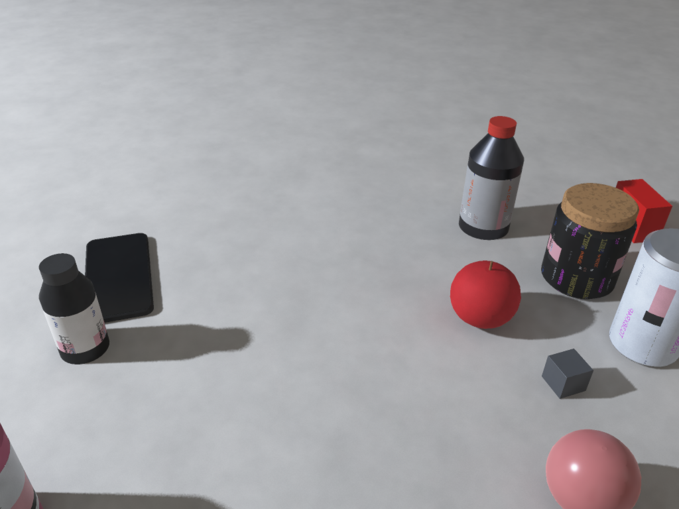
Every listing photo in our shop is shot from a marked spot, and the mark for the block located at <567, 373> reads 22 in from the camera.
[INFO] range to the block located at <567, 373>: 22 in.
